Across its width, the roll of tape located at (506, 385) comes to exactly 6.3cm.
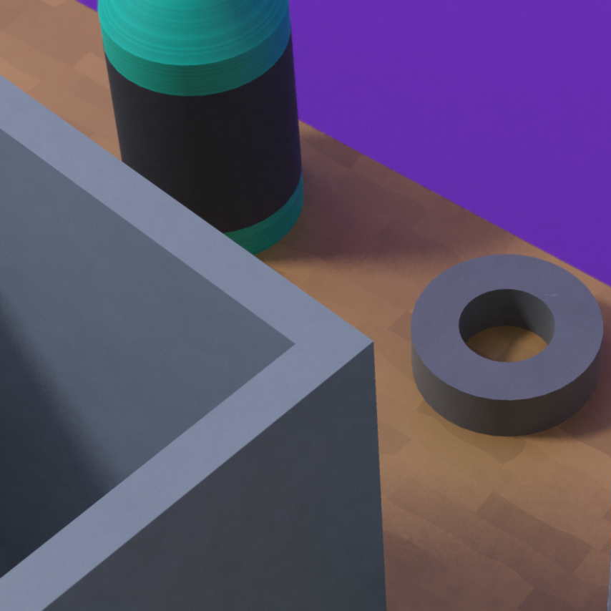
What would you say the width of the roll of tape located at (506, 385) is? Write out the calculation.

Real span = 6.3 cm (from the question)
There's nothing to calculate: the width is 6.3 cm.
